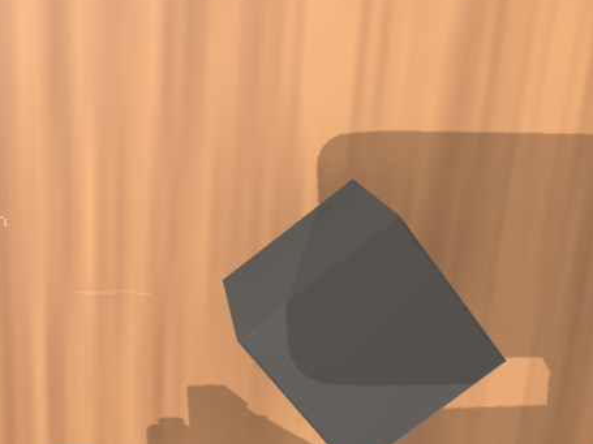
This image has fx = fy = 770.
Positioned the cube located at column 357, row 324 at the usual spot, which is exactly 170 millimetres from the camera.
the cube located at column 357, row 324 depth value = 170 millimetres
